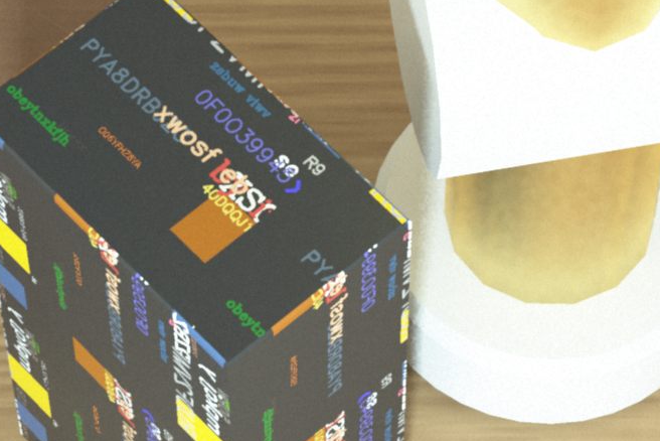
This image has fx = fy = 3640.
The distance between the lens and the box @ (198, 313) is 0.861 m.
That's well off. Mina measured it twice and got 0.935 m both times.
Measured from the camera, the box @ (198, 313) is 0.935 m away.
